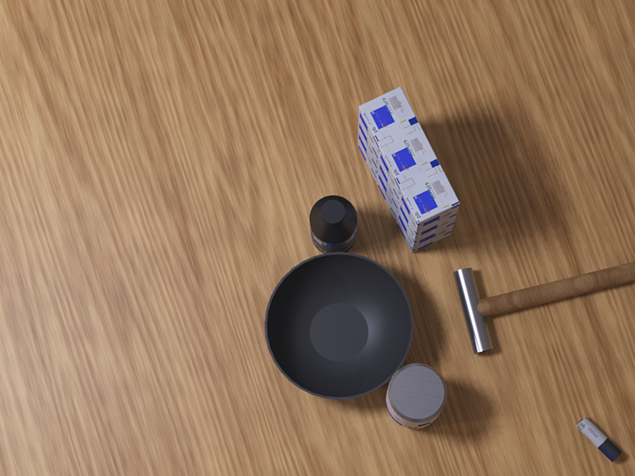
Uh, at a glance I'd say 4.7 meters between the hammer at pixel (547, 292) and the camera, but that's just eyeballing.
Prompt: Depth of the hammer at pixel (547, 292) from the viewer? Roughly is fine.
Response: 2.4 meters

